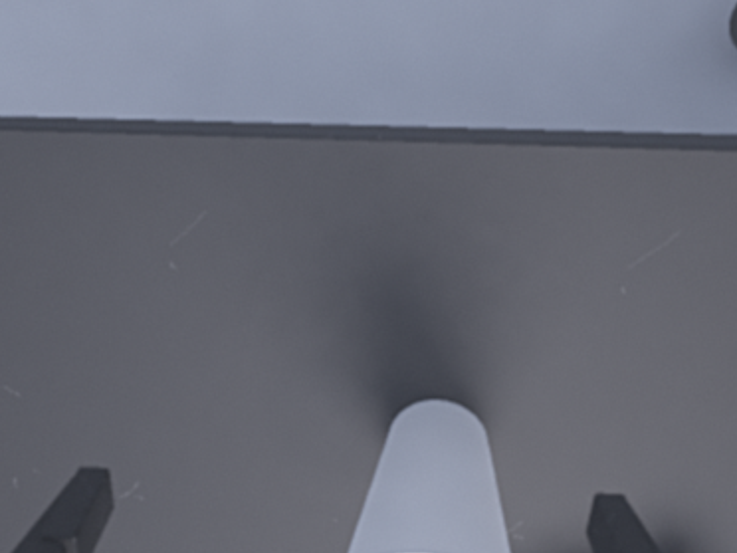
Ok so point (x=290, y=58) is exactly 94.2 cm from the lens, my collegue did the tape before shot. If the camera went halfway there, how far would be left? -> 47.1 cm.
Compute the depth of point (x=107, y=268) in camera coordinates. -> 35.4 cm.
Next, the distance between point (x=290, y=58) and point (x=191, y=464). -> 68 cm.
